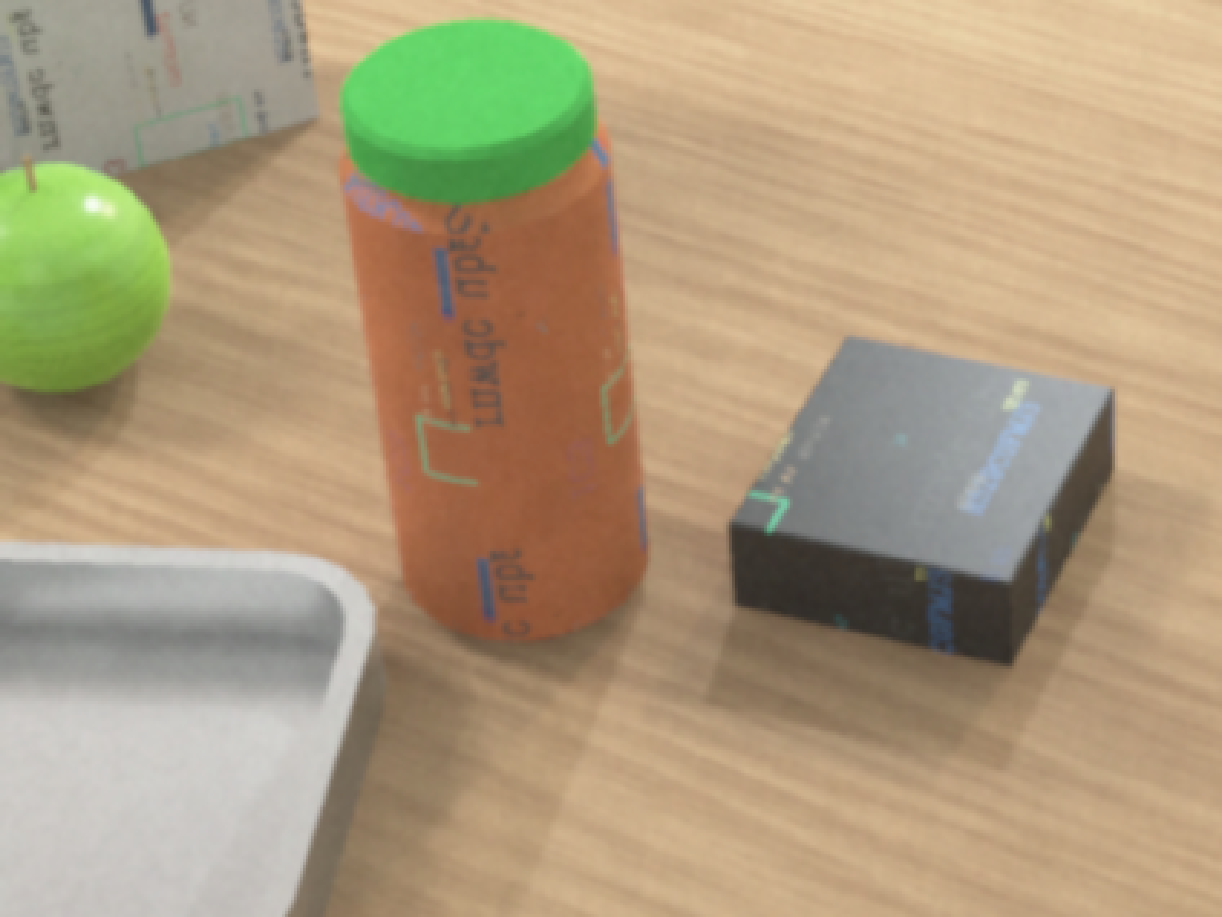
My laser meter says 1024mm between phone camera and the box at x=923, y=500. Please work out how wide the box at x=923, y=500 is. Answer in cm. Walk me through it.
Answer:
Distance ≈ 102.4 cm (your figure)
Endpoints: (767, 462), (1082, 532)
Span in the image = sqrt((1082 - 767)^2 + (532 - 462)^2) = 323 px
Focal length ≈ 3720 px
Real span = distance * span in the image / focal length = 102.4 * 323 / 3720 = 8.9 cm
